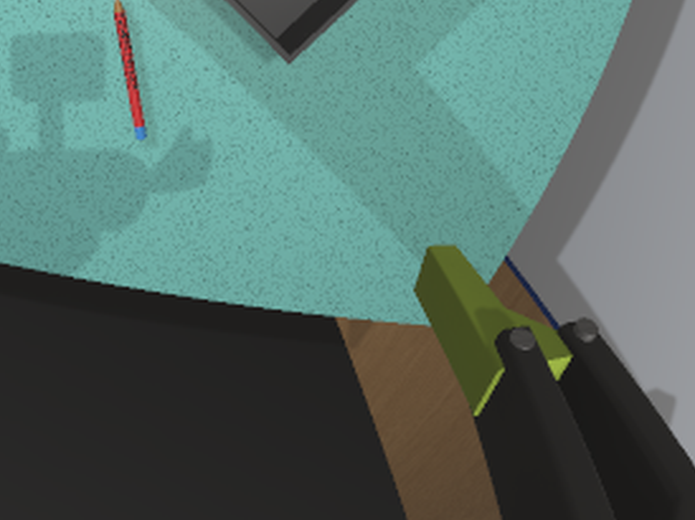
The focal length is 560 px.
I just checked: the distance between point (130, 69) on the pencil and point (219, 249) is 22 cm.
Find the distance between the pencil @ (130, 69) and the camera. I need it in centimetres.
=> 42
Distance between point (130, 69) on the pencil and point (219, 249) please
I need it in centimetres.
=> 22
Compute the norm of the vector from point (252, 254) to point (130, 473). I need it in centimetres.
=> 34.7
